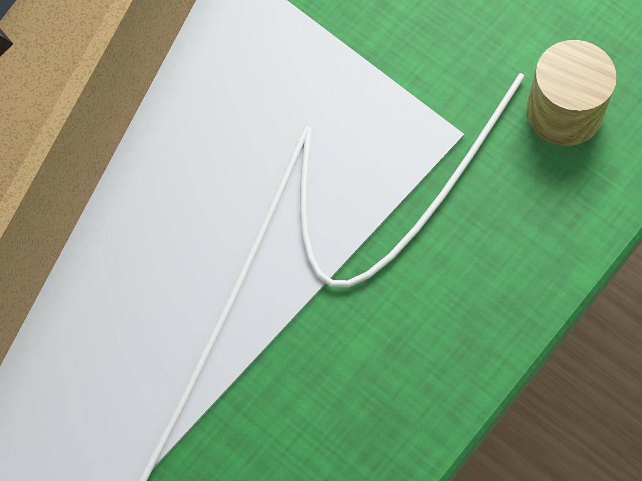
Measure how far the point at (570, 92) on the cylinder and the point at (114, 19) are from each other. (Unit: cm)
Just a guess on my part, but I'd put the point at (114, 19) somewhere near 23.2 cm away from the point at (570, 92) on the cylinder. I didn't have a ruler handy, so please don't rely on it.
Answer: Around 20.3 cm.
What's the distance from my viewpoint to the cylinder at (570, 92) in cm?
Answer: Around 67.9 cm.
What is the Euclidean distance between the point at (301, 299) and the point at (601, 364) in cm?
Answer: Around 75.2 cm.
